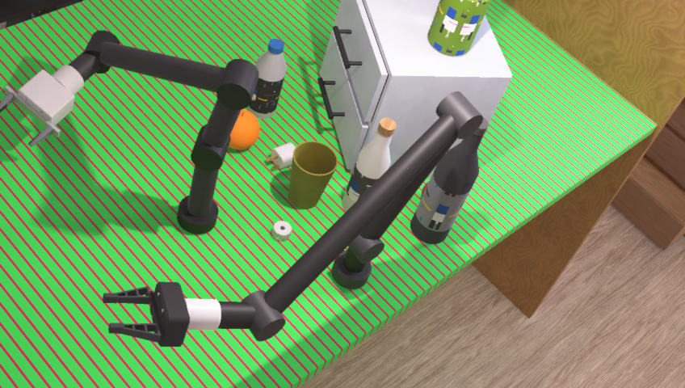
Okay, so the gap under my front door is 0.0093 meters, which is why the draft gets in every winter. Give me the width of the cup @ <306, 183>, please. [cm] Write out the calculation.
Depth ≈ 179.3 cm
Edges: (291, 172), (330, 177)
Span in the image = √((330 - 291)² + (177 - 172)²) = 39 px
Focal length ≈ 980 px
Physical span = depth × span in the image / focal length = 179.3 × 39 / 980 = 7.1 cm
